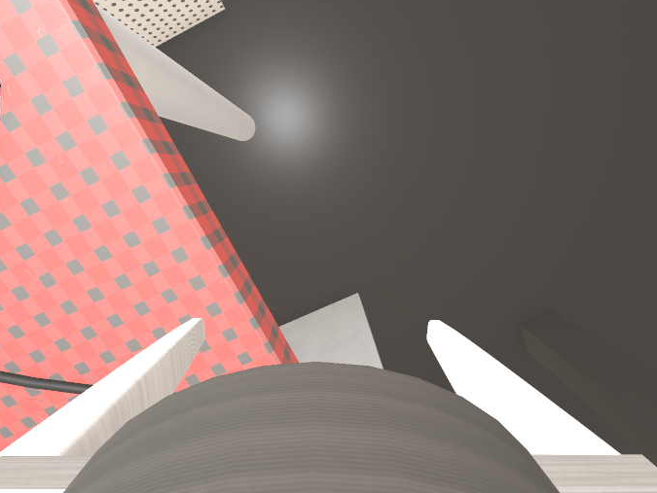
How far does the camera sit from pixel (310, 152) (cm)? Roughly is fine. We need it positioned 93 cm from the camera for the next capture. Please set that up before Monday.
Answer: Pixel (310, 152) sits about 105 cm away.
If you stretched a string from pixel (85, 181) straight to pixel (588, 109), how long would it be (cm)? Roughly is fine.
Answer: 142 cm or so.
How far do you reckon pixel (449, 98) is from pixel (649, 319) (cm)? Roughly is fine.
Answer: That's roughly 127 cm.
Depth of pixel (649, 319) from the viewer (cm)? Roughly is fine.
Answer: Looks like 128 cm.
